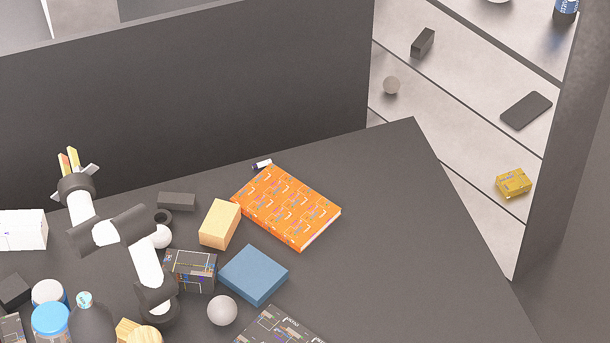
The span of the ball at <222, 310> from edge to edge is 7 centimetres.
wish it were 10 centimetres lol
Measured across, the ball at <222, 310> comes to 7 centimetres.
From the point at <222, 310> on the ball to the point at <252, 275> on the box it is 13 centimetres.
